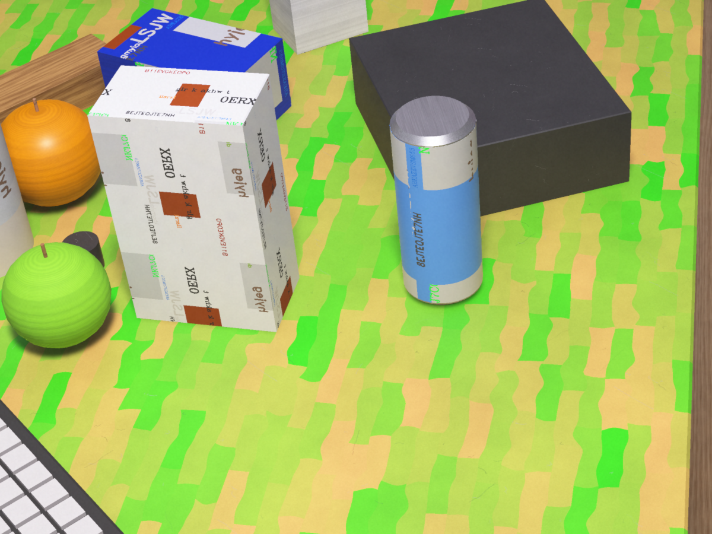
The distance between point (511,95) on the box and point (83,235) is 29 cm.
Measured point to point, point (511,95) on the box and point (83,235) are 29 cm apart.
